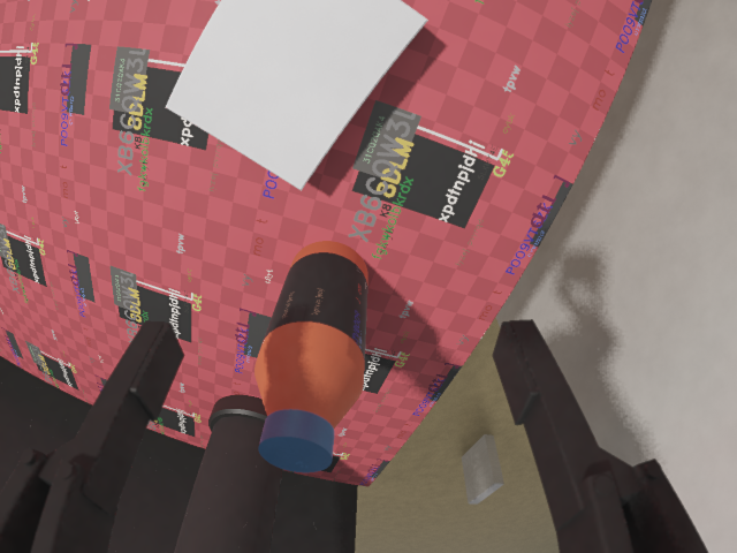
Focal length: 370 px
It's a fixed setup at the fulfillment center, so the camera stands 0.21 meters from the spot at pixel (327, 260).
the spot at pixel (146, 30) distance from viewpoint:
0.16 meters
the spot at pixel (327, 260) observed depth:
0.21 meters
